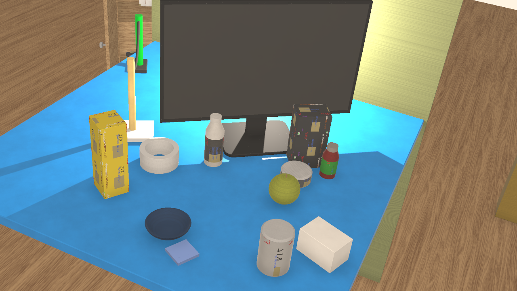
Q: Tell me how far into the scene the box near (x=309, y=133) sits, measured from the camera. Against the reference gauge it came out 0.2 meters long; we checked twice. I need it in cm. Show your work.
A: Actual size = 20.0 cm (your figure)
Opposite edges: (305, 163), (313, 104)
Apparent size = √((313 - 305)² + (163 - 104)²) = 60 px
Focal length ≈ 600 px
Distance = focal length · actual size / apparent size = 600 · 20.0 / 60 = 200.0 cm
